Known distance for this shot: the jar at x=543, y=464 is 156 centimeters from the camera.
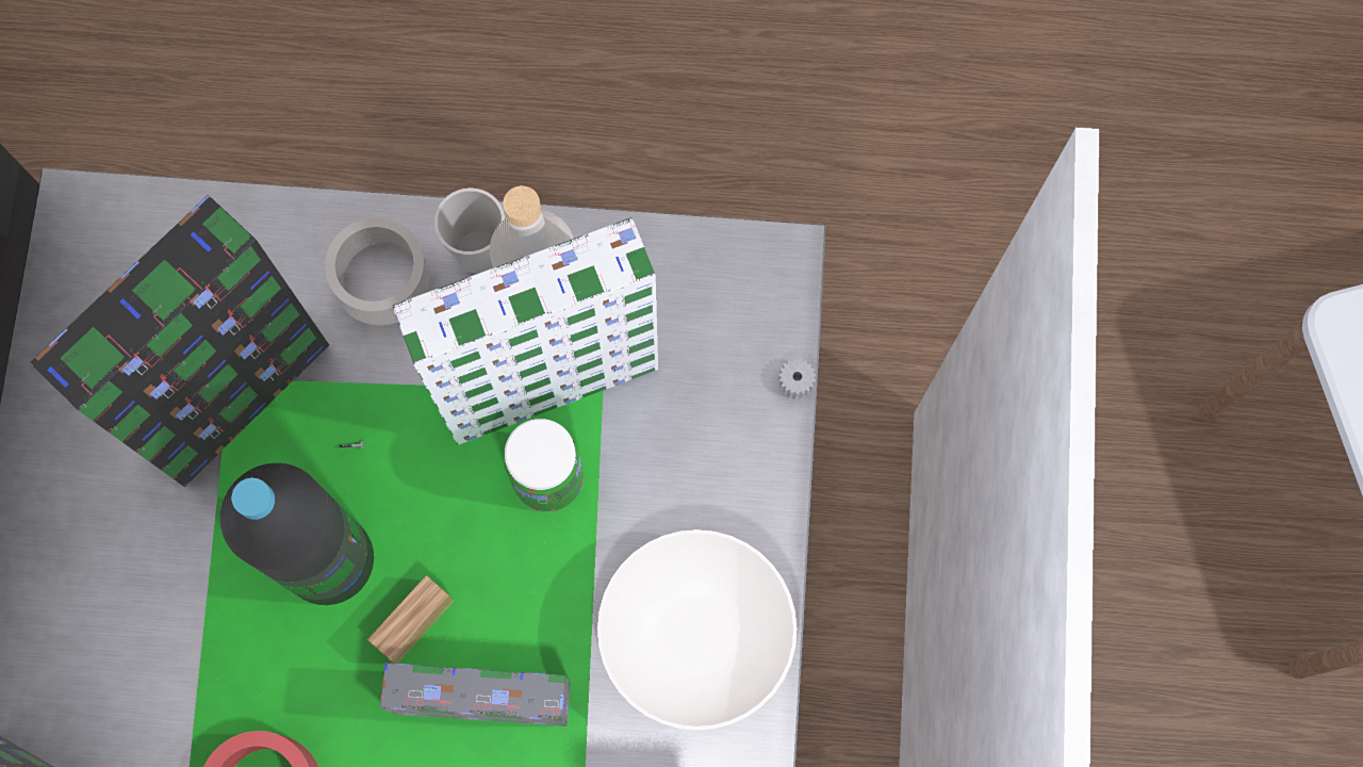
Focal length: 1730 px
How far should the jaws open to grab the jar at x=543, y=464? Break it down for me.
Depth ≈ 156.0 cm (as stated)
Endpoints: (510, 481), (578, 448)
Size in pixels = √((578 - 510)² + (481 - 448)²) = 76 px
Real size = depth · size in pixels / focal length = 156.0 · 76 / 1730 = 6.9 cm
